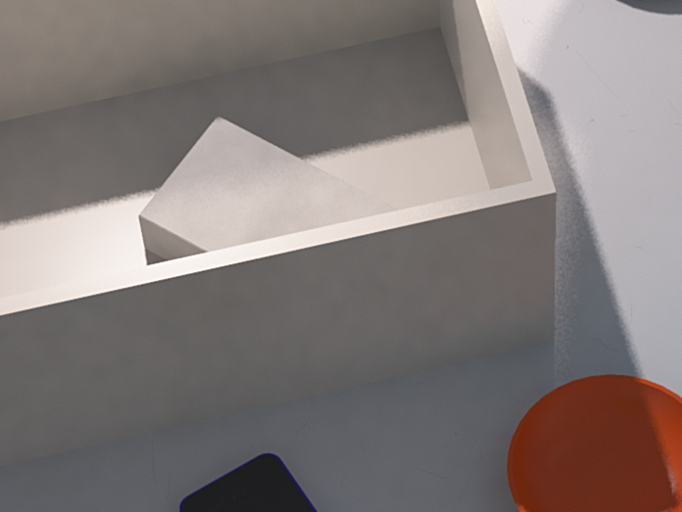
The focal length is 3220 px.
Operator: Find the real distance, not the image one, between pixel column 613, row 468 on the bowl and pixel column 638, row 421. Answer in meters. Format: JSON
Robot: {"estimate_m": 0.03}
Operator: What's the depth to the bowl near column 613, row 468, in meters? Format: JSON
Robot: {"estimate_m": 1.94}
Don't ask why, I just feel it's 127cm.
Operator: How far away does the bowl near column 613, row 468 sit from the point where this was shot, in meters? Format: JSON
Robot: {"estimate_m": 1.94}
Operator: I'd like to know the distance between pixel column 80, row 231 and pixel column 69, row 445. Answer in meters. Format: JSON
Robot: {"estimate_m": 0.16}
